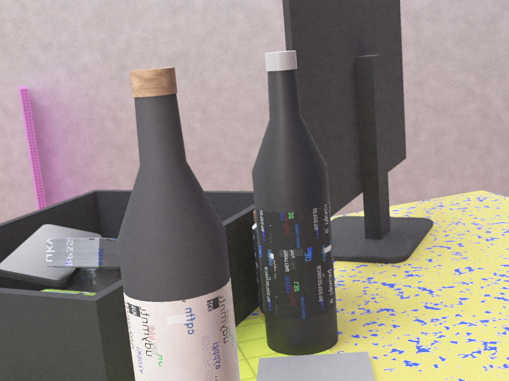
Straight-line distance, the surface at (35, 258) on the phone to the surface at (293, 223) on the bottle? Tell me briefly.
My estimate is 0.304m.

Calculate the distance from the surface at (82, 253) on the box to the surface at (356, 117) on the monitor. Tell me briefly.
Roughly 0.472m.

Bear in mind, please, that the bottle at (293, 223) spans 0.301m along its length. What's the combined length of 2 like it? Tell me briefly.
It works out to 0.602m.

